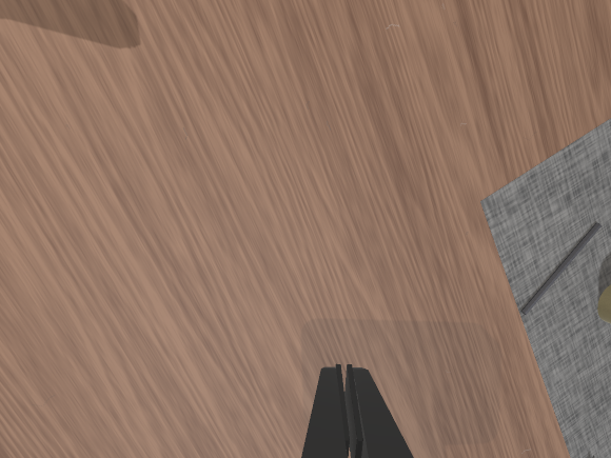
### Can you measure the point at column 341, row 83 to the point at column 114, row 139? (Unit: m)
approximately 0.103 m

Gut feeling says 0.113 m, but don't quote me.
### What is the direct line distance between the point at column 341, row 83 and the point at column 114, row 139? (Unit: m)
approximately 0.103 m

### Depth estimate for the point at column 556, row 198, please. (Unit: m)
approximately 0.288 m

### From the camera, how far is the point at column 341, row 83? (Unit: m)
approximately 0.227 m

